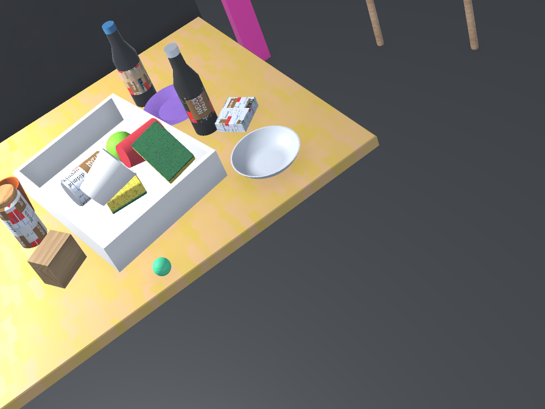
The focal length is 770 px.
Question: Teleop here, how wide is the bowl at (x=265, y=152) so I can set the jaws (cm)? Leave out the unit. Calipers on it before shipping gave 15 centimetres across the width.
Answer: 15

